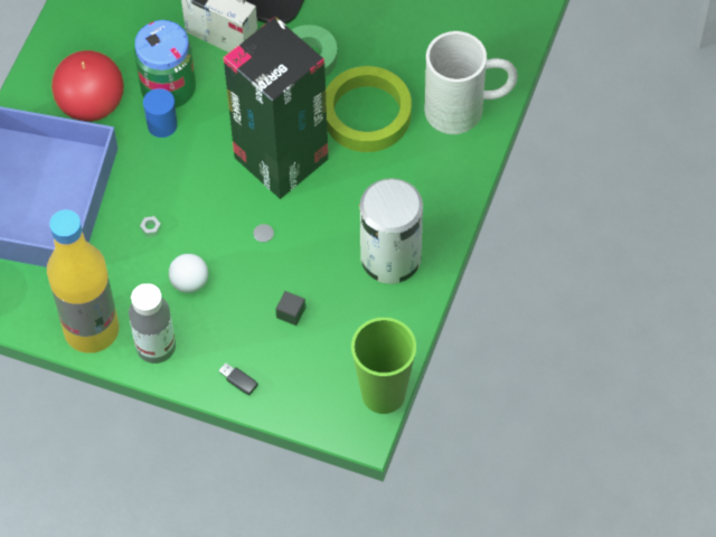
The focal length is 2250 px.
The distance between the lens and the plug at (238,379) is 7.8ft.
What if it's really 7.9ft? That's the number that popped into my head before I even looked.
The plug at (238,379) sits 7.8ft from the camera.
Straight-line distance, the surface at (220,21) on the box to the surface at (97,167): 0.7ft.
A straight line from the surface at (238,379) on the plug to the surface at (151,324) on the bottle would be 0.4ft long.
